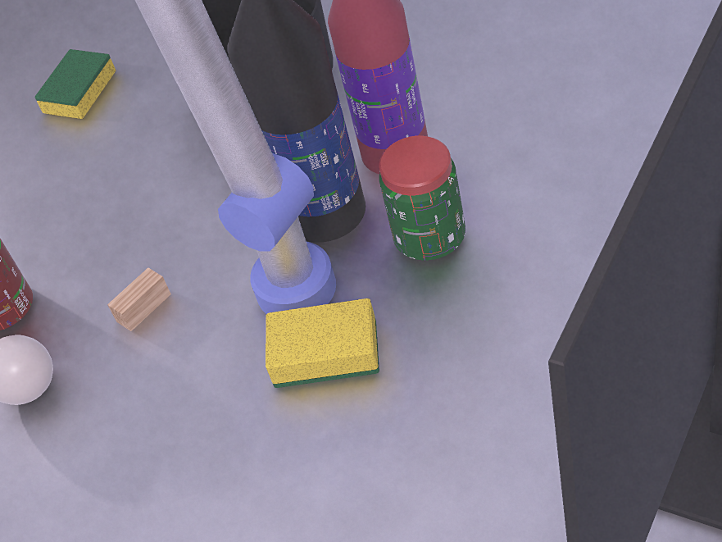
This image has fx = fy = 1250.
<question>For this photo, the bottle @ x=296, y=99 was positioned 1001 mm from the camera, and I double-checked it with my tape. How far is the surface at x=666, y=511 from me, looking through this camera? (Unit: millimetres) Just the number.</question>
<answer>896</answer>
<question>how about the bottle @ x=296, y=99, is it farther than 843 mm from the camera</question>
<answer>Yes</answer>
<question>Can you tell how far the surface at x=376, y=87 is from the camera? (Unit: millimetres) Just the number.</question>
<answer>1085</answer>
